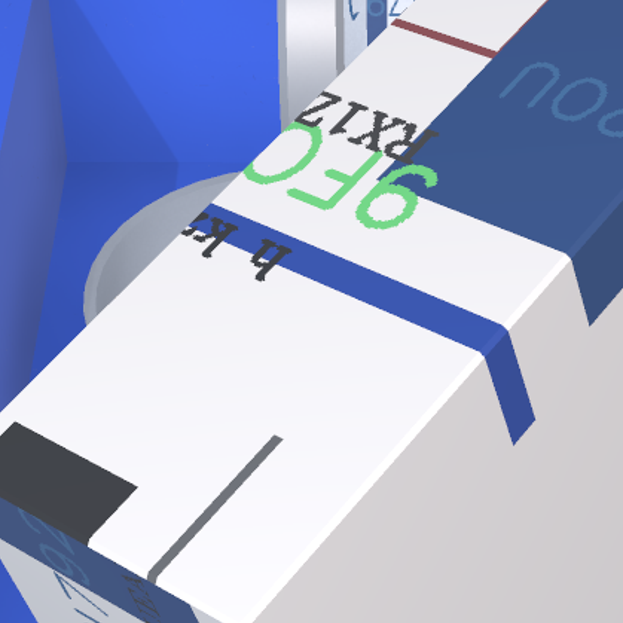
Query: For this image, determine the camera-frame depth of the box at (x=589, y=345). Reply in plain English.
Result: 0.339 meters, roughly.
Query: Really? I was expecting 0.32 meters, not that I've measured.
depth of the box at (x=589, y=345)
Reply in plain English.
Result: Looks like 0.339 meters.
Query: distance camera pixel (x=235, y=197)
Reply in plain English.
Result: The camera is 0.354 meters from pixel (x=235, y=197).
